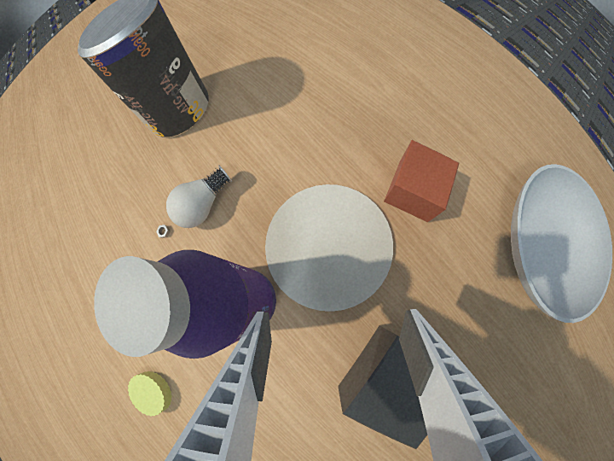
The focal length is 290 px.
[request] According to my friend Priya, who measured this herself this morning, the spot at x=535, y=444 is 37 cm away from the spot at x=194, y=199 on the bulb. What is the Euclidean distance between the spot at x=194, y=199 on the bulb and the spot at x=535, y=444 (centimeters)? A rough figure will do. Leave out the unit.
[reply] 37
